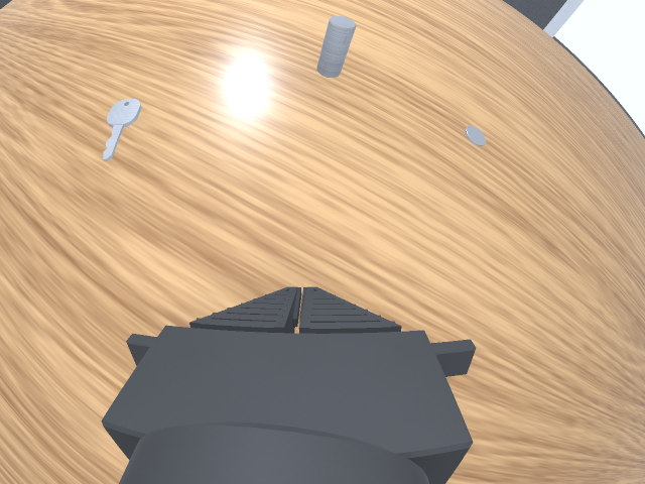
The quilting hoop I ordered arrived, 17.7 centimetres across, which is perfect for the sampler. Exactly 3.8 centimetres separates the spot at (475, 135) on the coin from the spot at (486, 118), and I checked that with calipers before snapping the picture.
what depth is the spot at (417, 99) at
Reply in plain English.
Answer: 21 centimetres from the camera.
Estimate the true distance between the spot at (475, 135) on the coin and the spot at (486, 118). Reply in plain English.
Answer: That's given as 3.8 centimetres.
